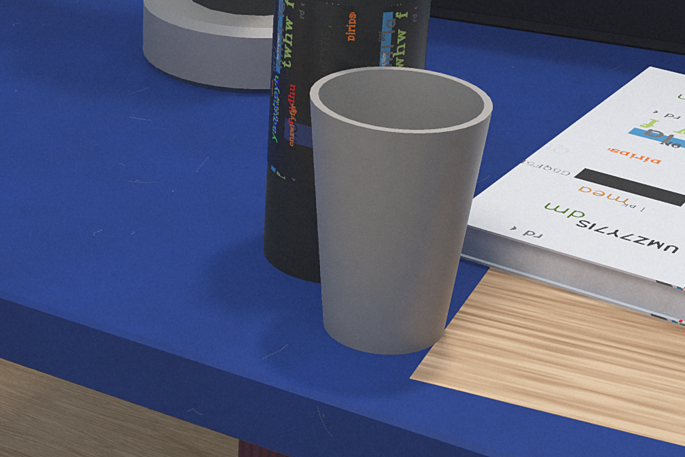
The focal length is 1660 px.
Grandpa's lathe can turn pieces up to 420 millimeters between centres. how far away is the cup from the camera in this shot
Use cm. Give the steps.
Physical span ≈ 10.6 cm
Opposite edges: (401, 67), (401, 353)
Apparent span = 353 - 67 = 286 px
Distance from the camera = focal length × physical span / apparent span = 1660 × 10.6 / 286 = 61.5 cm
